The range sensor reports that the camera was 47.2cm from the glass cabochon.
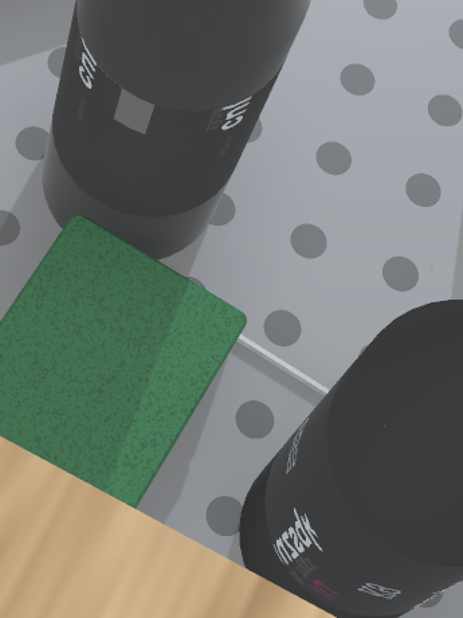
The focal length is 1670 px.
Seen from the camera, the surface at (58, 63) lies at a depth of 56.7cm.
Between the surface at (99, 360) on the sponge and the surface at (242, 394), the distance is 5.6cm.
